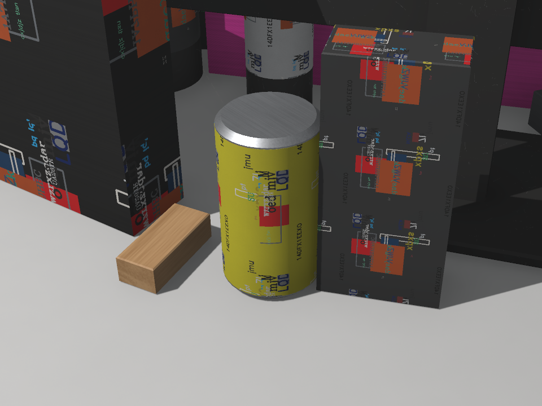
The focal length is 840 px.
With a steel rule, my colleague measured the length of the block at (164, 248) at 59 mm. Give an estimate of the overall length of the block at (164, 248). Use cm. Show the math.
True span ≈ 5.9 cm, as given
So the length is 5.9 cm.
